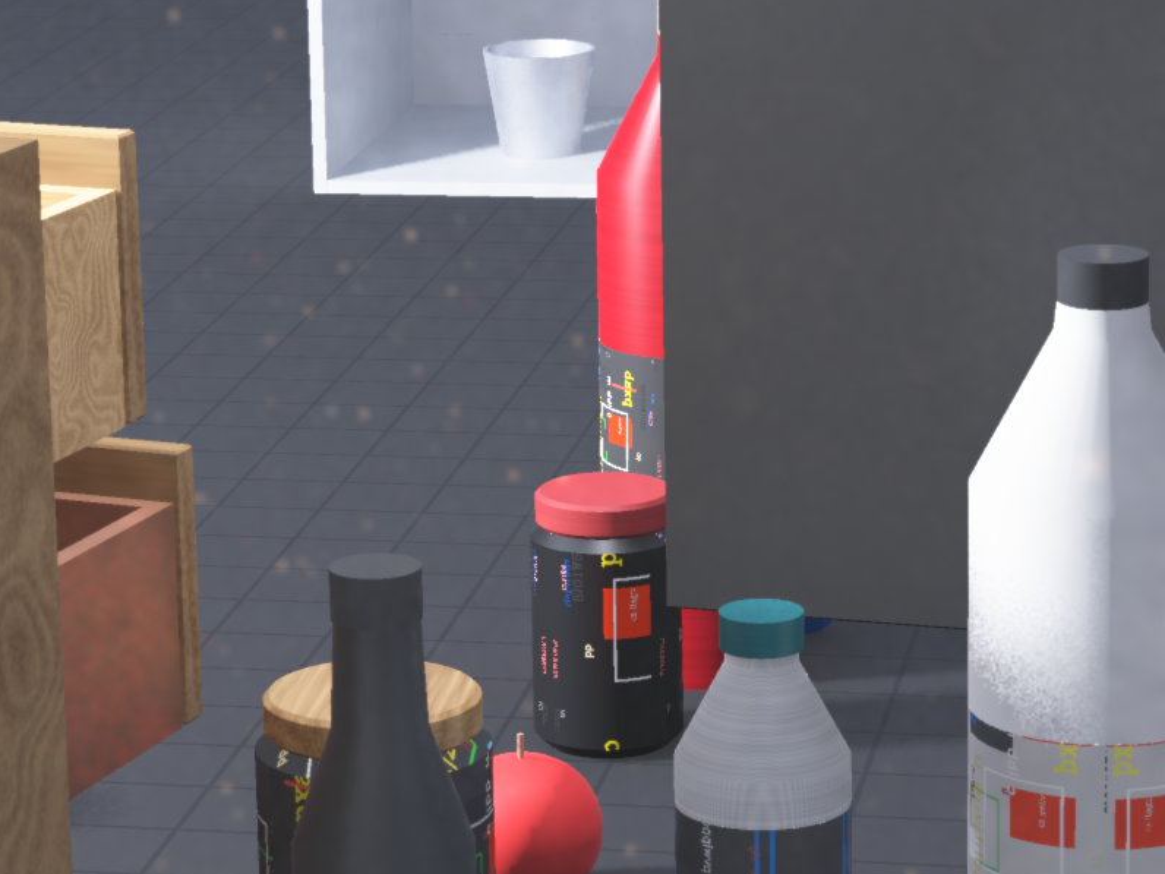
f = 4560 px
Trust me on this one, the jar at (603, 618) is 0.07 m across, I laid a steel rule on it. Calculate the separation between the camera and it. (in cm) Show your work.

Real size = 7.0 cm (your figure)
Opposite edges: (531, 616), (680, 613)
Size in the image = sqrt((680 - 531)^2 + (616 - 613)^2) = 149 px
Depth = focal length * real size / size in the image = 4560 * 7.0 / 149 = 214.2 cm
